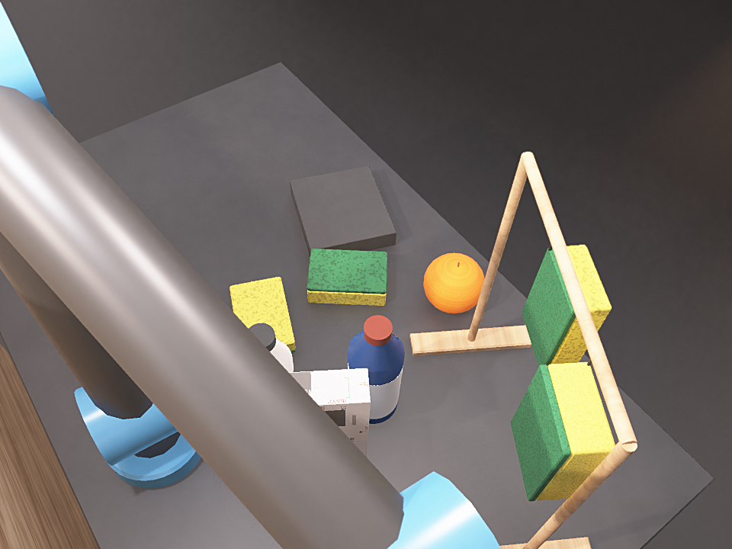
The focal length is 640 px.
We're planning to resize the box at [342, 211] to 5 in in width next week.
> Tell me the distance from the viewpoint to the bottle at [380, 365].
27 in
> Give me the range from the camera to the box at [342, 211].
37.7 in
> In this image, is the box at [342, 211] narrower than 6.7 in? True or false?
True
